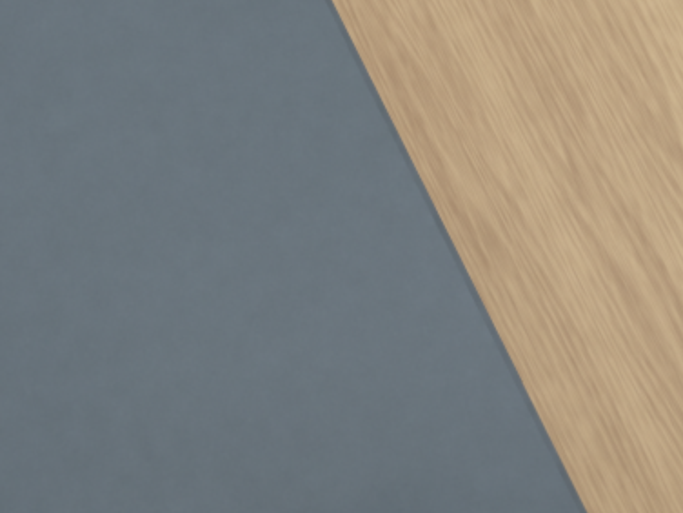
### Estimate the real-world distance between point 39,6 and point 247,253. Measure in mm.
95 millimeters

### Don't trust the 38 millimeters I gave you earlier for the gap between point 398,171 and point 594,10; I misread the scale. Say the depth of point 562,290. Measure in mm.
871 millimeters

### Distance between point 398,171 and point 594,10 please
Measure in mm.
731 millimeters

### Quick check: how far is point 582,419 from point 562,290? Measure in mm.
131 millimeters

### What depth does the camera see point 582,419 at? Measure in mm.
857 millimeters

